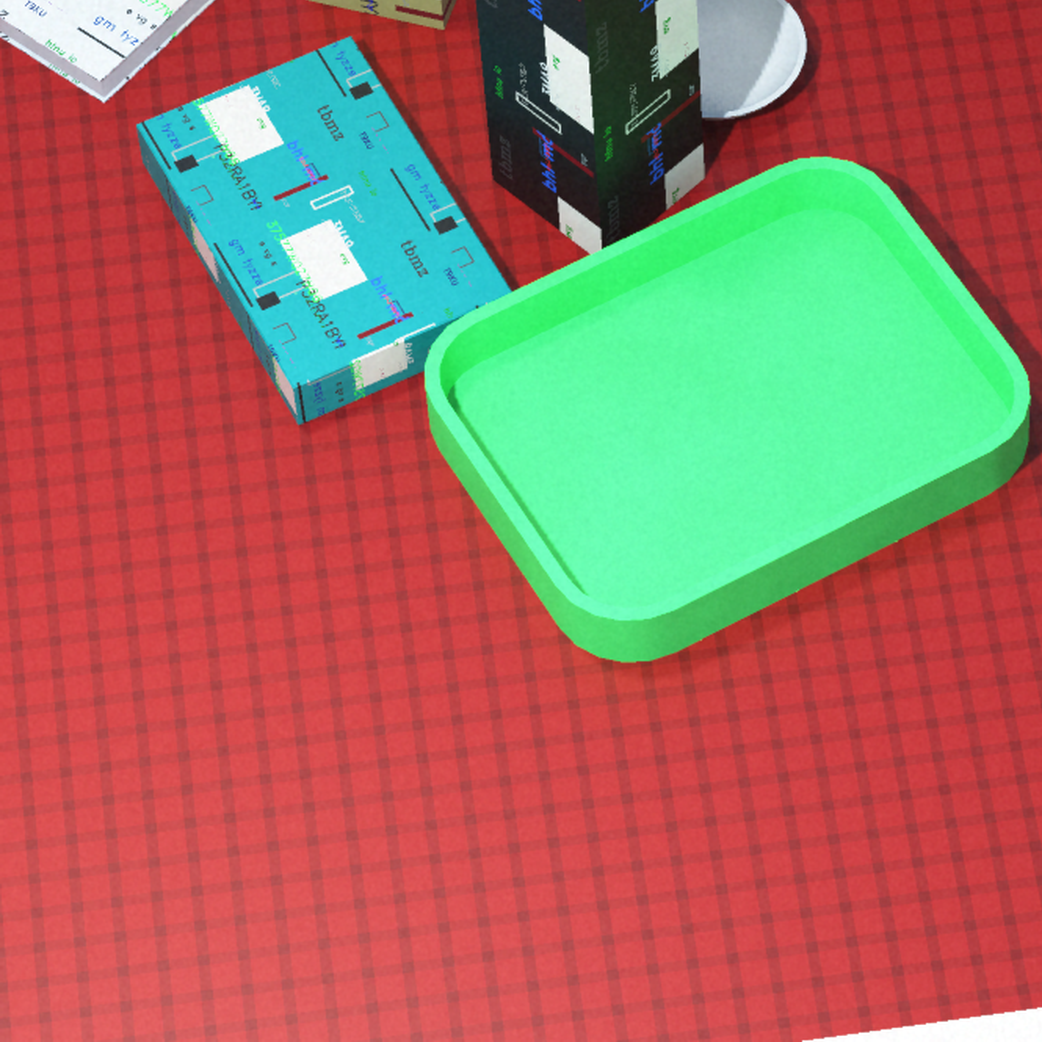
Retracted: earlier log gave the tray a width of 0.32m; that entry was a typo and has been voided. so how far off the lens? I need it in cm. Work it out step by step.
True size ≈ 24.2 cm
Opposite edges: (489, 524), (963, 285)
Apparent size = √((963 − 489)² + (524 − 285)²) = 531 px
Focal length ≈ 5570 px
Distance = focal length × true size / apparent size = 5570 × 24.2 / 531 = 253.8 cm
